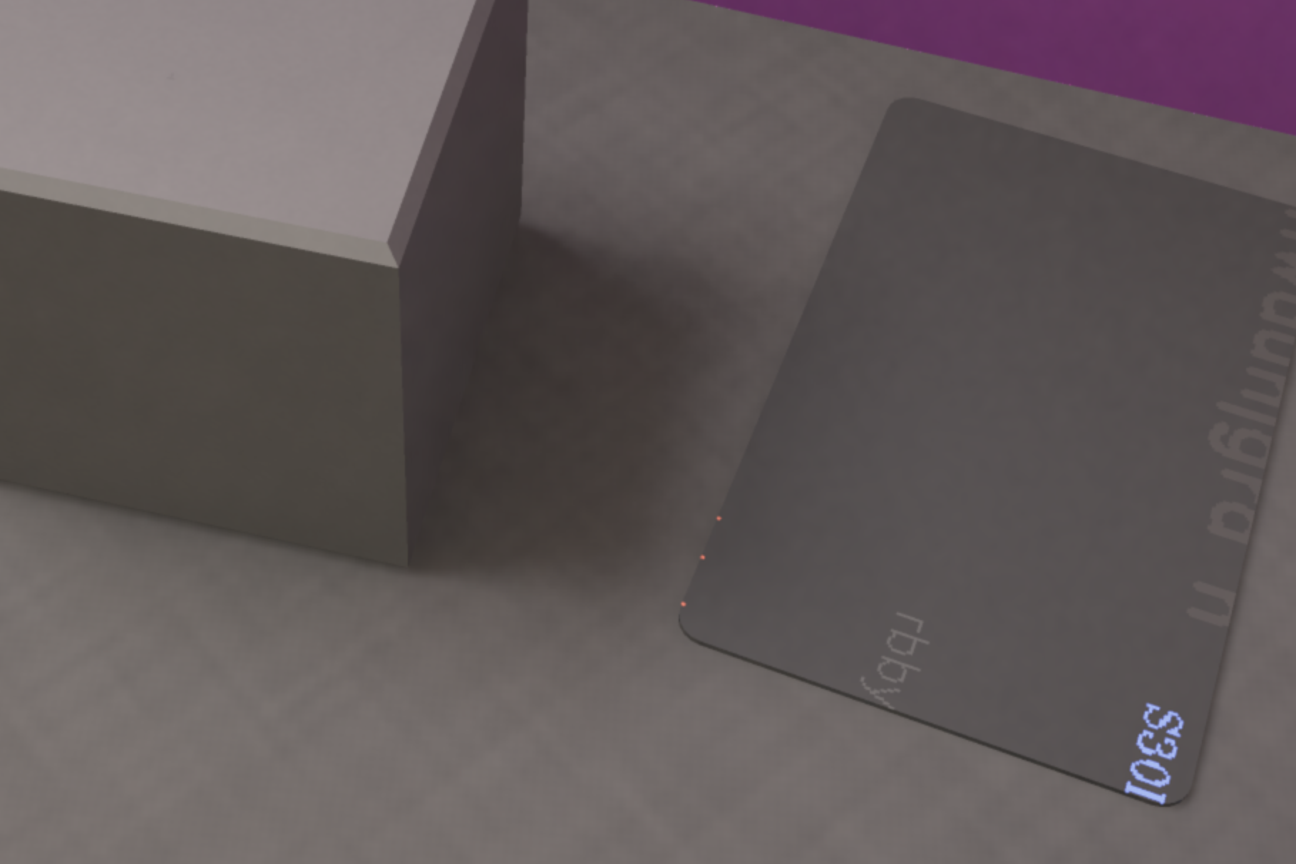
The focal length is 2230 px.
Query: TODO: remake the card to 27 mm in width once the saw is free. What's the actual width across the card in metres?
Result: approximately 0.054 m
